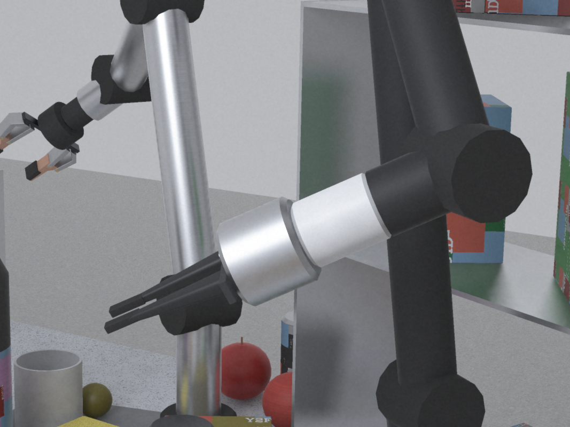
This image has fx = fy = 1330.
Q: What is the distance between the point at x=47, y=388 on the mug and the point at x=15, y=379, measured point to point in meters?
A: ~0.05 m
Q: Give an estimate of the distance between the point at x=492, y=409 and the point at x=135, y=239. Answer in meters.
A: ~2.35 m
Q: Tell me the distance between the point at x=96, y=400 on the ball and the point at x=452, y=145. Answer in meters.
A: ~0.78 m
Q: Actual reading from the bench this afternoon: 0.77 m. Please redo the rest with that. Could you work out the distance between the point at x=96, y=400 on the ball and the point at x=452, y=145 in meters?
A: 0.77 m
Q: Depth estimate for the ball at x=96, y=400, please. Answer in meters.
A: ~1.59 m
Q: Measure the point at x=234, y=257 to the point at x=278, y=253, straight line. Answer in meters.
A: ~0.03 m
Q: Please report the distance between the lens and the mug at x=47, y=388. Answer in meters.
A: ~1.52 m
